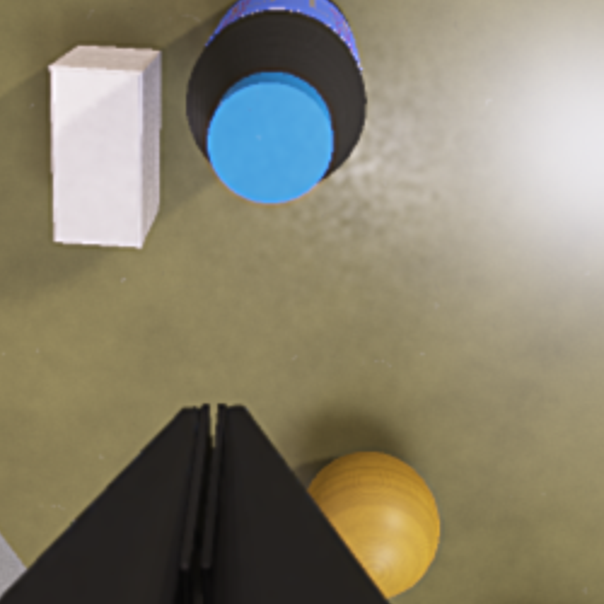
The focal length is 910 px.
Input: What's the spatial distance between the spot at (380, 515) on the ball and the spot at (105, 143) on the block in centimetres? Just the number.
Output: 17.4
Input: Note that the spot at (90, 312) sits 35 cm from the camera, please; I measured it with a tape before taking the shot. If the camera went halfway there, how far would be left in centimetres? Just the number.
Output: 17.5
